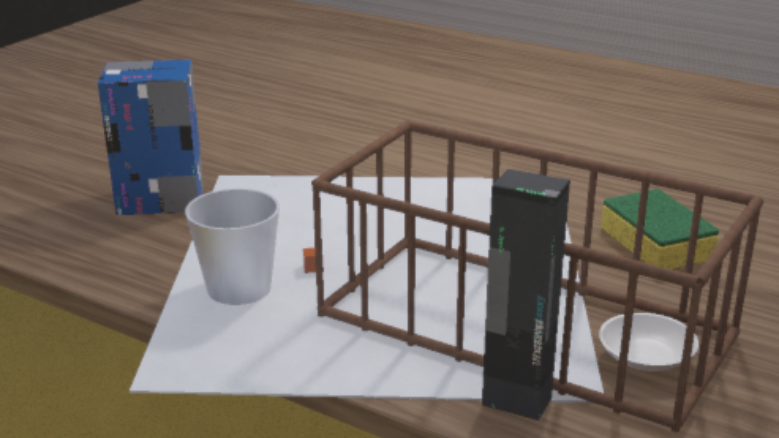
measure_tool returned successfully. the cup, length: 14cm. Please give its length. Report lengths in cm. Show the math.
Physical span ≈ 14.0 cm (given)
Answer: 14.0 cm
